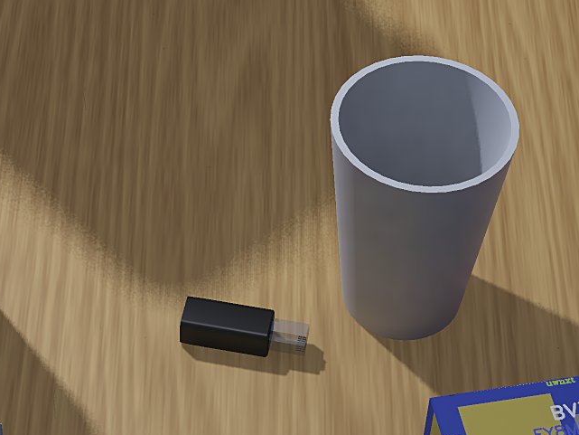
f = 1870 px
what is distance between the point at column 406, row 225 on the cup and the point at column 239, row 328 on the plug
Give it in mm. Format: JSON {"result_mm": 91}
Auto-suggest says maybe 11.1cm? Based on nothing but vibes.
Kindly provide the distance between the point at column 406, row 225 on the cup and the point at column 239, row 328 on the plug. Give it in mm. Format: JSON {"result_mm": 91}
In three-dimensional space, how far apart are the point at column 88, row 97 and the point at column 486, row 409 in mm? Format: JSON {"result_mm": 269}
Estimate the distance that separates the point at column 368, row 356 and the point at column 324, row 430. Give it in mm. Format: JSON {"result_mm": 42}
